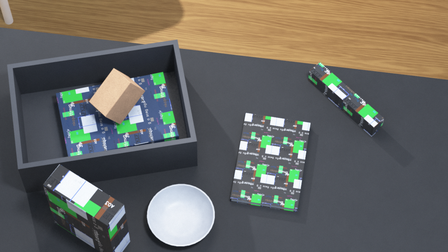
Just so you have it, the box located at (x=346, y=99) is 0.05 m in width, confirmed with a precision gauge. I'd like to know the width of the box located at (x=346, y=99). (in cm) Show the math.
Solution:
Real size = 5.0 cm (given)
There's nothing to calculate: the width is 5.0 cm.
